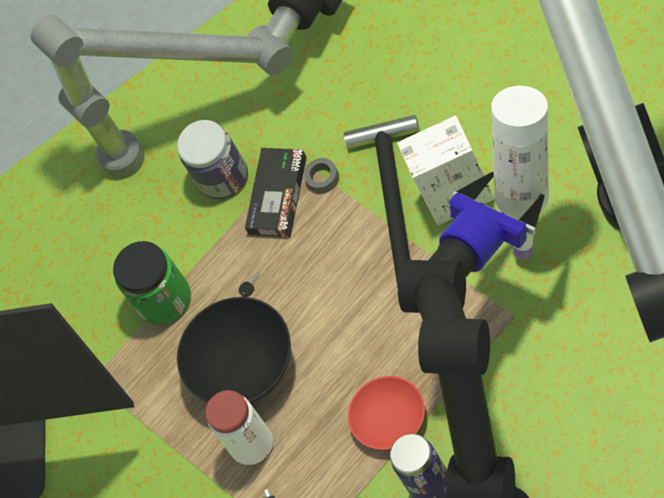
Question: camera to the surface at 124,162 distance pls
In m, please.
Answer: 4.38

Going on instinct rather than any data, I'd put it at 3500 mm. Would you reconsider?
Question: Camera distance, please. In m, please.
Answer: 4.38

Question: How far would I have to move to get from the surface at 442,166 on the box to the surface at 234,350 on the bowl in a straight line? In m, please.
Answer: 0.42

